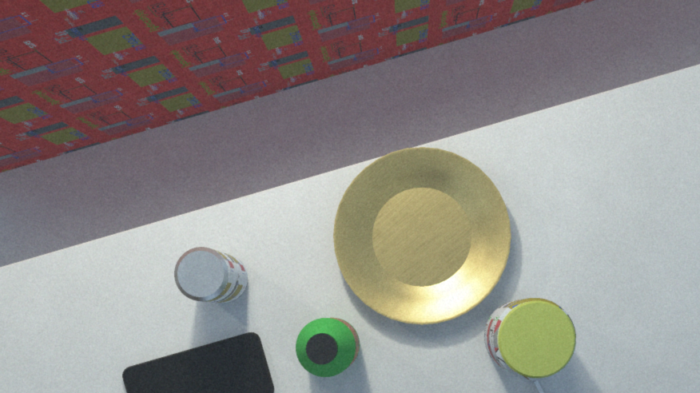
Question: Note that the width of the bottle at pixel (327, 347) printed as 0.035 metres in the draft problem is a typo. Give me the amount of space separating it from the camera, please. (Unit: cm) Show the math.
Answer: Actual size ≈ 6.2 cm
Endpoints: (296, 347), (359, 347)
Size in the image = 359 - 296 = 63 px
Focal length ≈ 1080 px
Depth = focal length * actual size / size in the image = 1080 * 6.2 / 63 = 106.3 cm
